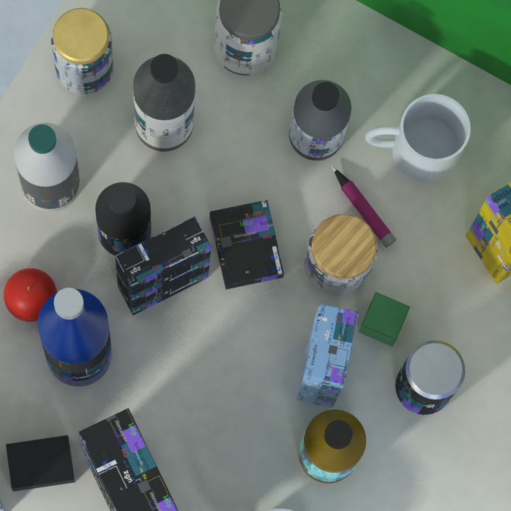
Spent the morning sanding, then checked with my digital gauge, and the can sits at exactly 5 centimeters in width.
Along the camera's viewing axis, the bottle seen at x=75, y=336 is 183 centimeters out.
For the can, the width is 5 centimeters.
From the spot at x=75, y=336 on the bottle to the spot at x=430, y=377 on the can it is 31 centimeters.
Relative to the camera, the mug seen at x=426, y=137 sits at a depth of 205 centimeters.
